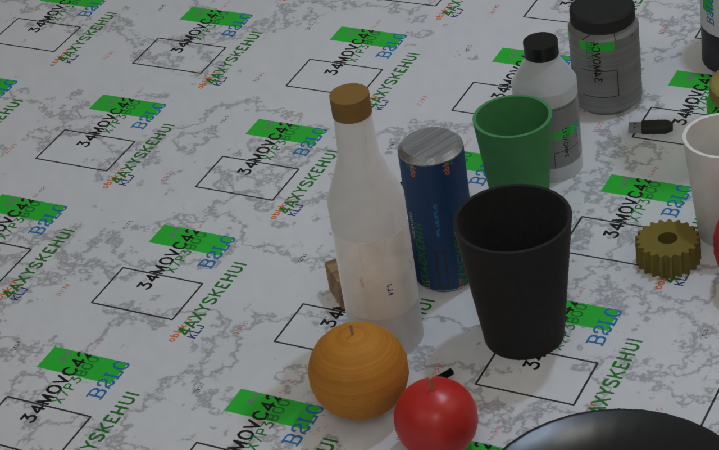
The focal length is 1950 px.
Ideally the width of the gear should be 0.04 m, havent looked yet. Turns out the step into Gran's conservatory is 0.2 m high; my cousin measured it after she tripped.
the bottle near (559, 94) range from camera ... 1.67 m
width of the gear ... 0.05 m
